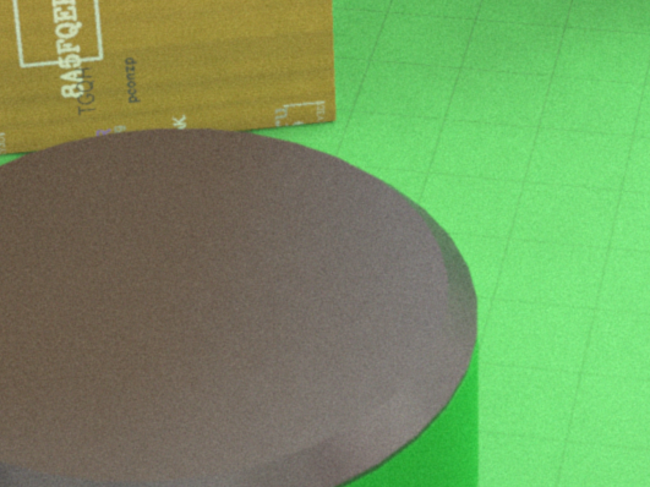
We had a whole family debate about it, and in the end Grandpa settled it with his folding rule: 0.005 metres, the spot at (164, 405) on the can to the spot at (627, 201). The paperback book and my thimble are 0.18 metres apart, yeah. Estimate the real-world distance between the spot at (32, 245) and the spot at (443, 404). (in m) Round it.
0.06 metres
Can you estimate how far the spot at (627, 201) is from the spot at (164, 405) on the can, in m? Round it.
It looks closer to 0.12 metres, so I'd double-check that 0.005 metres.
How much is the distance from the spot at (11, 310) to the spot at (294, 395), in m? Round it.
0.04 metres
